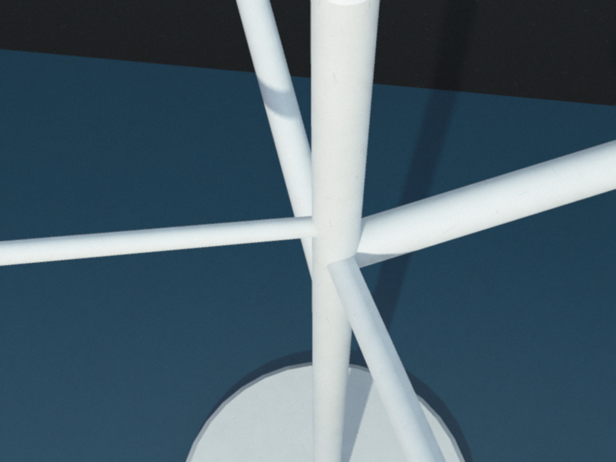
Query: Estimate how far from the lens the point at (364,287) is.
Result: ~27.6cm
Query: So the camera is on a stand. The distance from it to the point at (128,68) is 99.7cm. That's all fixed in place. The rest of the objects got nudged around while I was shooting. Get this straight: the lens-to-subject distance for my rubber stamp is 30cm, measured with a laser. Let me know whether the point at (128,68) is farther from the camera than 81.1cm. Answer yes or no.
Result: Yes
